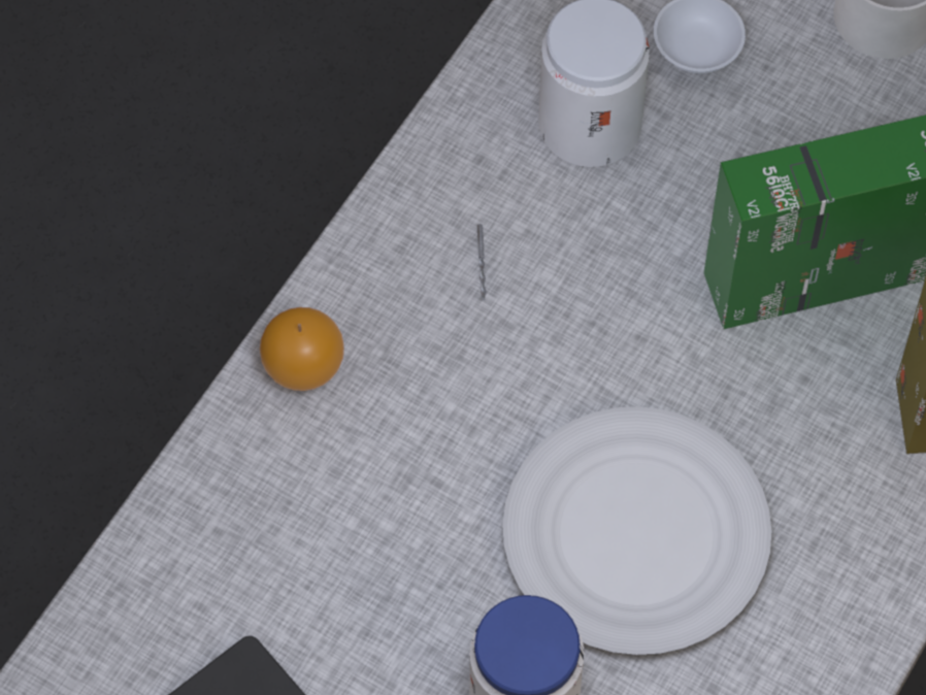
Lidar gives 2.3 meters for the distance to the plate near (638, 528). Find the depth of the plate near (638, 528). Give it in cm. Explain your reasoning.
Depth: about 230.0 cm (your figure)
No estimate is needed, so the answer is 230.0 cm.
